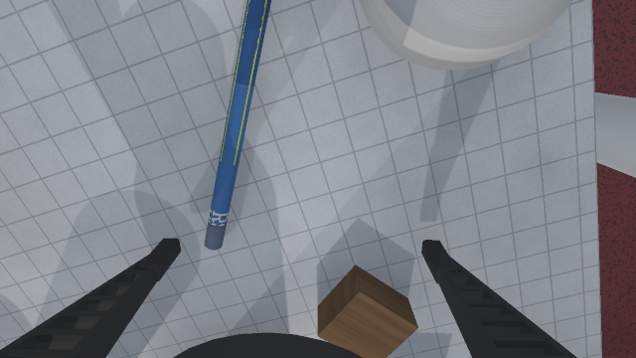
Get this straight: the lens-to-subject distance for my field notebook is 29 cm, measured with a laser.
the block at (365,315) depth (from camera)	14 cm
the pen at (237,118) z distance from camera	12.2 cm
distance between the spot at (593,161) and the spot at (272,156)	13 cm
